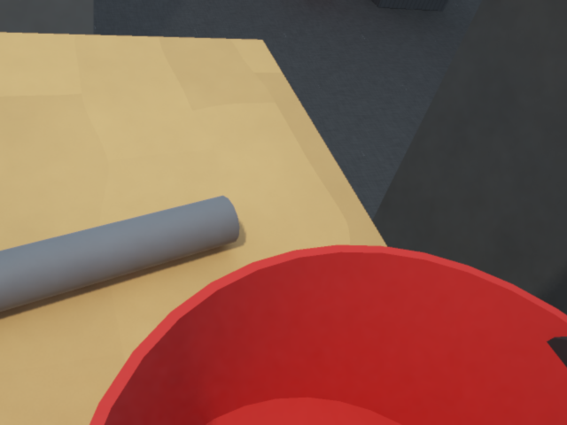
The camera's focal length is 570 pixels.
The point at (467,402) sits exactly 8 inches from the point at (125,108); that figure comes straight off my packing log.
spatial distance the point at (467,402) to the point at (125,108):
8 inches
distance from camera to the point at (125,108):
11 inches
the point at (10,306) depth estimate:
7 inches
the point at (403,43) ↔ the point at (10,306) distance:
73 inches
